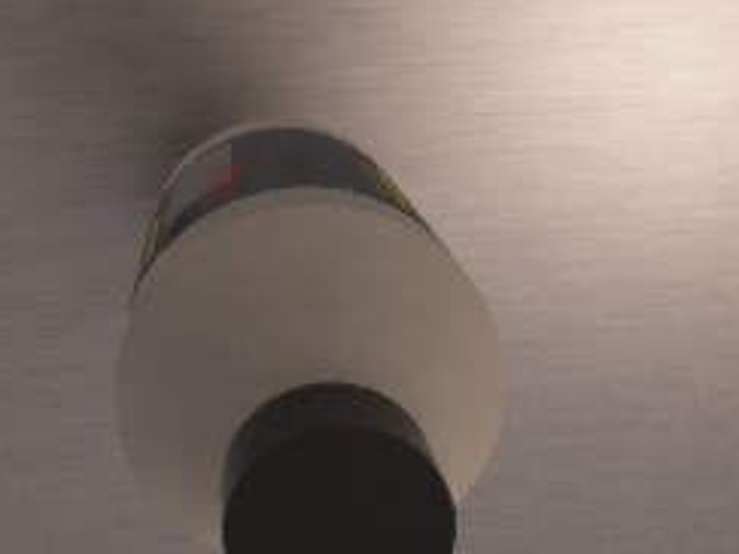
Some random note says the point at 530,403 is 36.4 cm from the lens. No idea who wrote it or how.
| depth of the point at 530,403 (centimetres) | 27.6 |
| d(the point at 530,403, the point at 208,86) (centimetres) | 12.3 |
